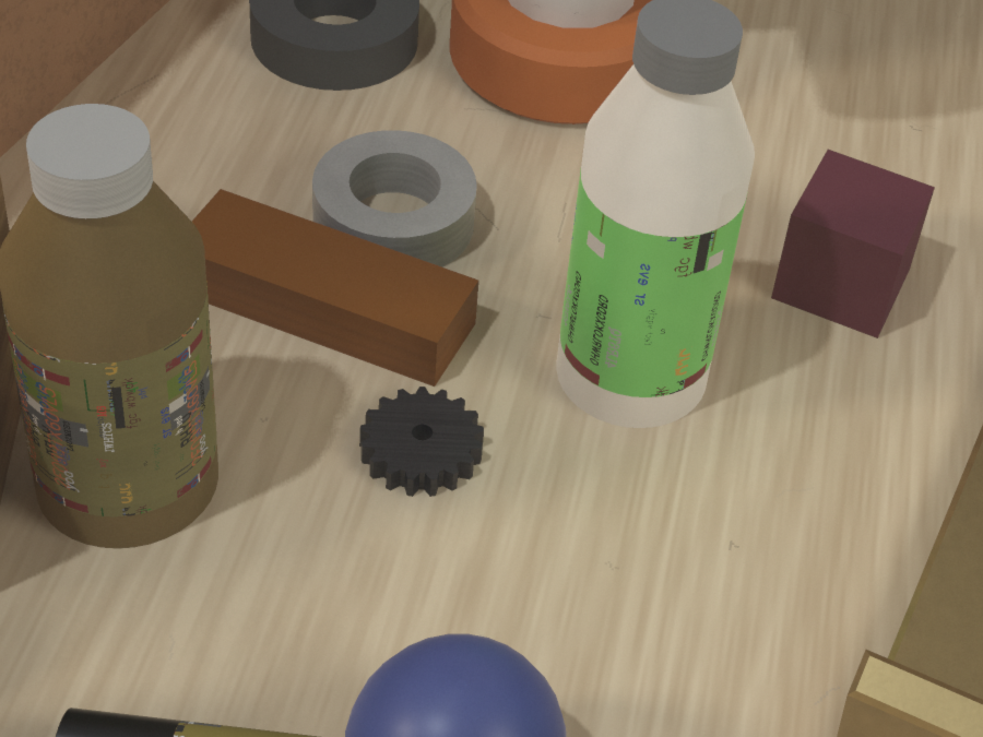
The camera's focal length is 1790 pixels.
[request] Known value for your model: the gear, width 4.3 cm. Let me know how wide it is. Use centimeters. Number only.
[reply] 4.3
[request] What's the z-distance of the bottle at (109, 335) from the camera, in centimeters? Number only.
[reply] 52.7
